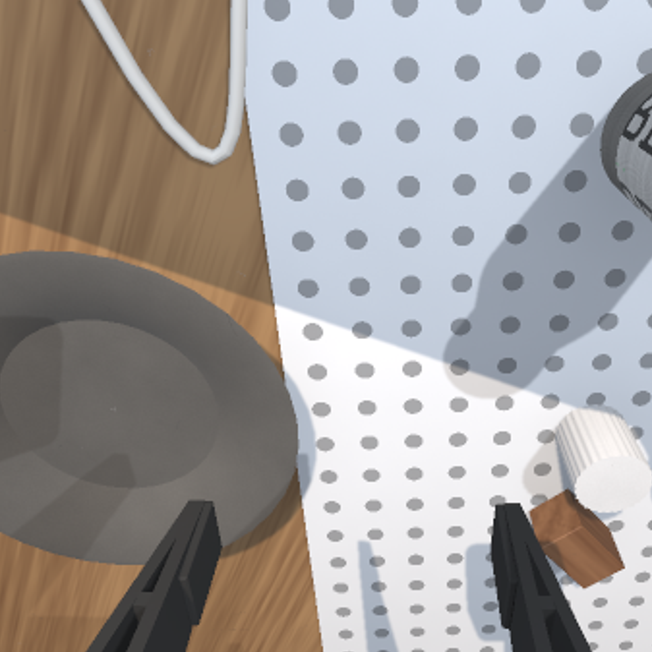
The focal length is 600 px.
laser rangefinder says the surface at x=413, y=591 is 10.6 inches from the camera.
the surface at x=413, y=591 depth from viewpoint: 10.6 inches.
